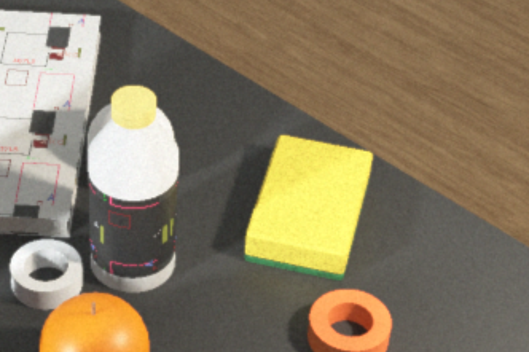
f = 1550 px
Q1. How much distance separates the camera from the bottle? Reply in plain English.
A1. The bottle sits about 1054 mm away.

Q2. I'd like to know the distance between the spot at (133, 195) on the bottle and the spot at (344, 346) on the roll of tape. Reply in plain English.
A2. My estimate is 179 mm.

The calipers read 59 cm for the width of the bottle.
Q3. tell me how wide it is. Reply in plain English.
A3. It looks closer to 59 mm, so I'd double-check that 59 cm.

